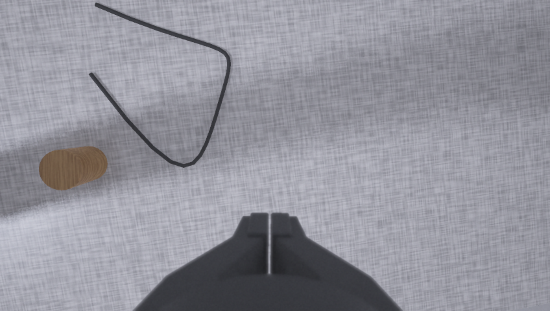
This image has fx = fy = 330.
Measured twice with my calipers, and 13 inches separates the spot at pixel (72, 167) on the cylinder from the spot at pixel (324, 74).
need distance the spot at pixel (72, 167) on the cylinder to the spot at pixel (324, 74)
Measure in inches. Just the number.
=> 13
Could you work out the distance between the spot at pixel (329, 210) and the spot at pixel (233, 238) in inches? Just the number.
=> 14.3
